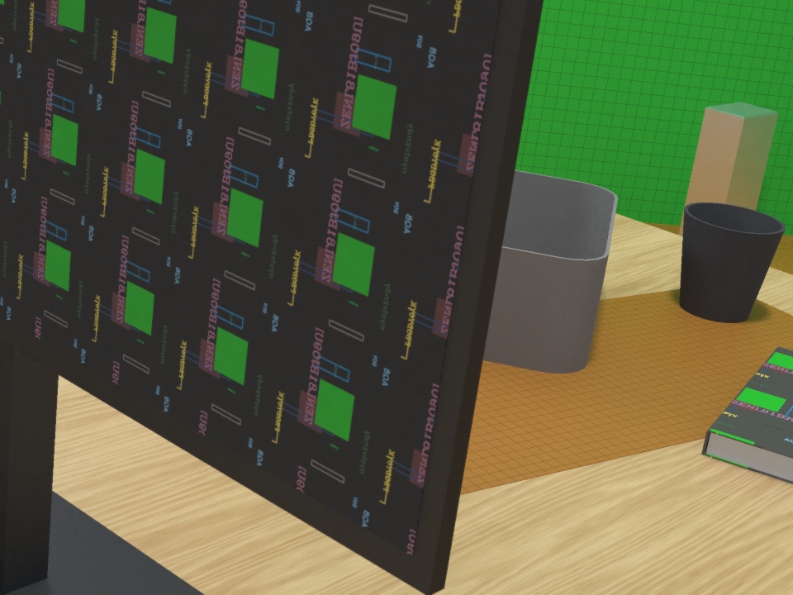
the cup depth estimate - 117.5 centimetres.
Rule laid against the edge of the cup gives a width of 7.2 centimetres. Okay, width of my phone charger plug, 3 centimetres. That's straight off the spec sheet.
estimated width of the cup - 7.2 centimetres.
